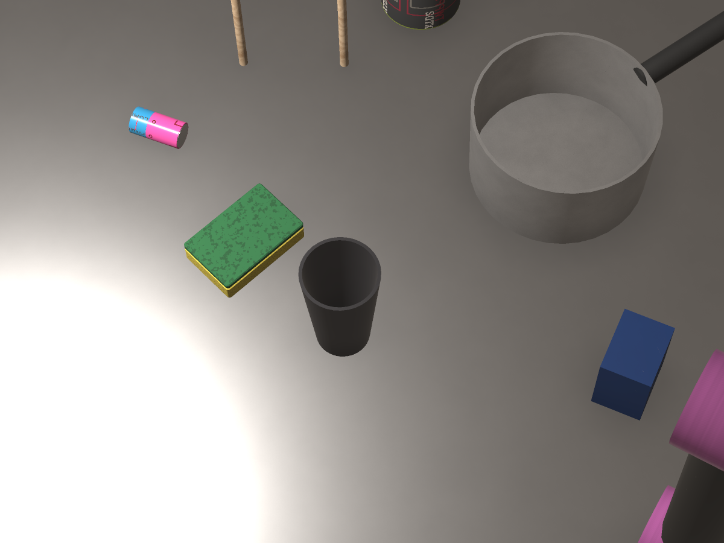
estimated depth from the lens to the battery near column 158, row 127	5.2 feet
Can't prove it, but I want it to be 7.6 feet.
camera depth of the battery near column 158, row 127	5.2 feet
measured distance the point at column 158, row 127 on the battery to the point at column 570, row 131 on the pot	1.3 feet
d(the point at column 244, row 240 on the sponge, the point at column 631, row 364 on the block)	1.2 feet
